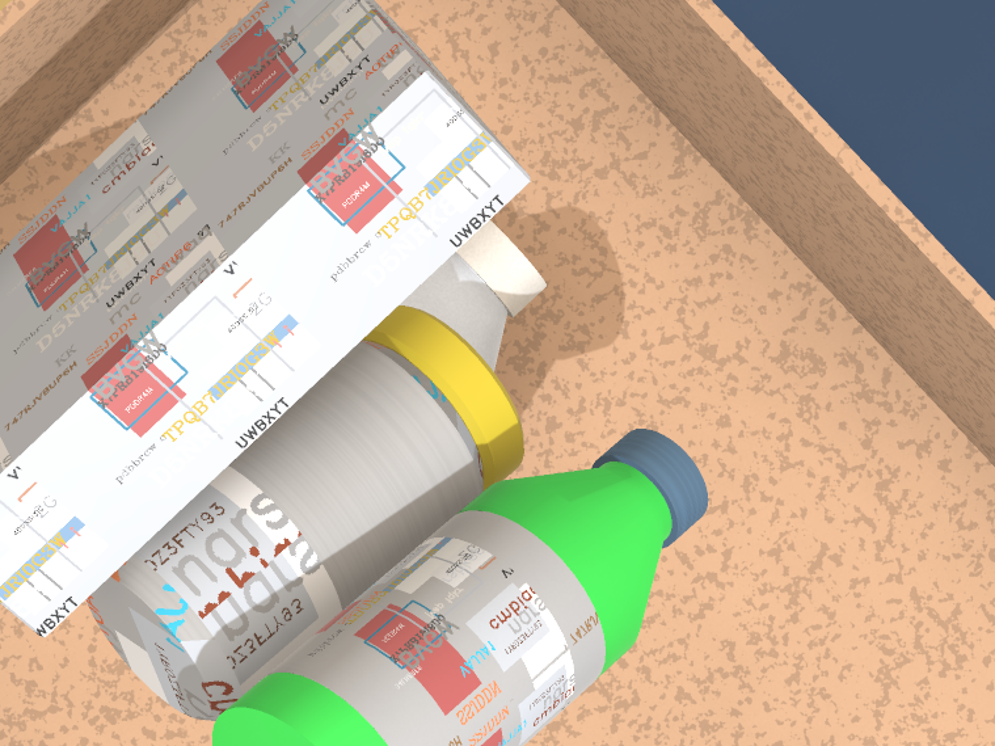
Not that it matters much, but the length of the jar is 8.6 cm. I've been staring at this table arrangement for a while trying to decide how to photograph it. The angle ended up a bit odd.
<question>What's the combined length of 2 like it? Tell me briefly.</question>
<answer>That would be 17.2 cm.</answer>
